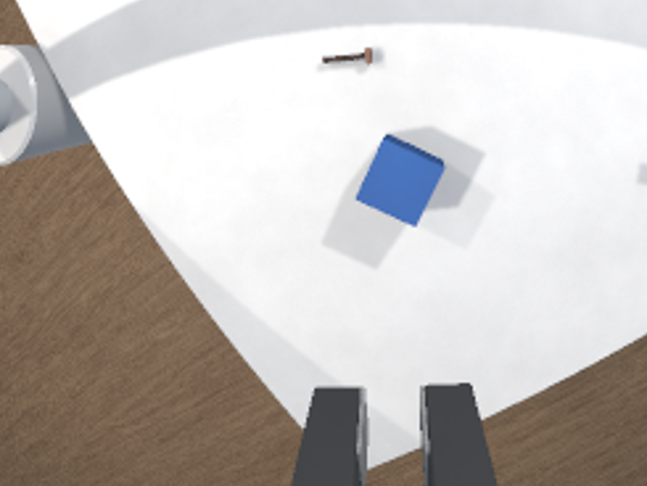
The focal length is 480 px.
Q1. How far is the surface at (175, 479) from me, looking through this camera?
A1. 1660 millimetres.

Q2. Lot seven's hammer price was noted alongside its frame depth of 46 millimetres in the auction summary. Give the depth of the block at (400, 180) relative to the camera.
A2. 249 millimetres.

